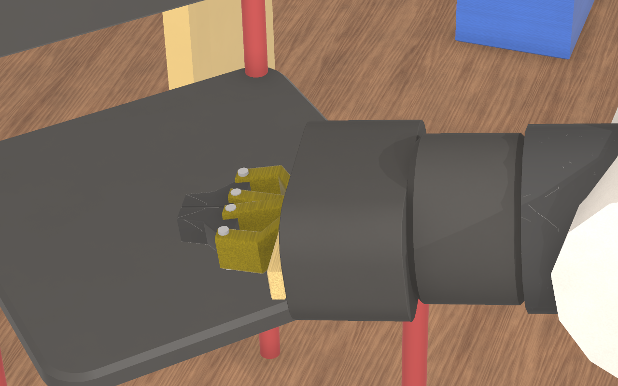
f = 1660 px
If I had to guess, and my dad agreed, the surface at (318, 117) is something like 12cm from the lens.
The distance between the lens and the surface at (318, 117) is 192cm.
